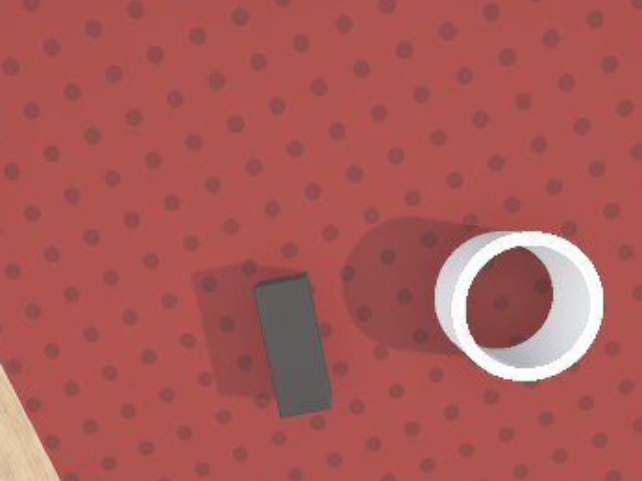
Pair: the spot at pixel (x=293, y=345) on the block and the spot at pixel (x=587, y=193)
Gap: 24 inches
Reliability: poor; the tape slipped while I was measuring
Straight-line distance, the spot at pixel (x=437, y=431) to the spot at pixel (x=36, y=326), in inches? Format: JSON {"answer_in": 11.7}
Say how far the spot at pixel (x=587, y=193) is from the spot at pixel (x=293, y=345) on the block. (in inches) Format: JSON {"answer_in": 8.9}
